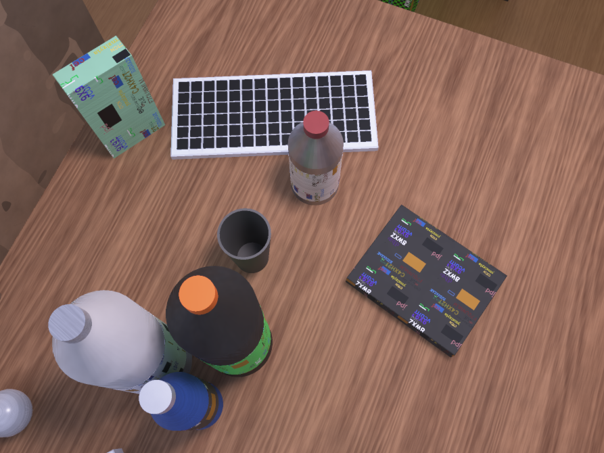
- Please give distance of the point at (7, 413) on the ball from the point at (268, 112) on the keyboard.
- 520 millimetres.
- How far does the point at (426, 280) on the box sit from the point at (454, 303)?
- 47 millimetres.
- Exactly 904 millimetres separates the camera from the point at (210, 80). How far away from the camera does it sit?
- 904 millimetres.
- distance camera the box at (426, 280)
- 791 millimetres.
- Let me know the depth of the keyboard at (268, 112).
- 882 millimetres.
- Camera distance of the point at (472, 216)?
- 844 millimetres.
